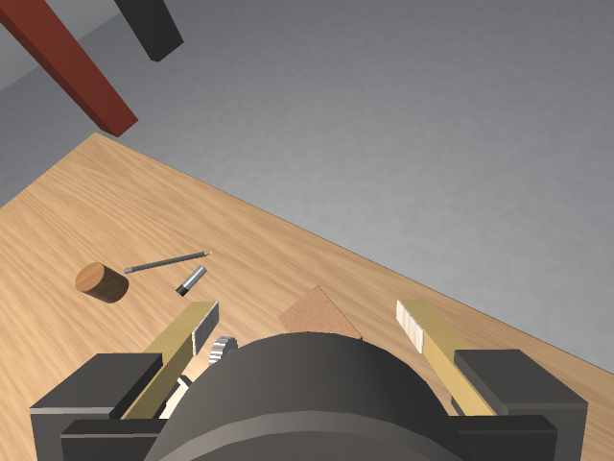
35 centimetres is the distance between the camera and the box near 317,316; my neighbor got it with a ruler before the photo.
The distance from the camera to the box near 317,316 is 35 centimetres.
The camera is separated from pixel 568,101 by 168.3 centimetres.
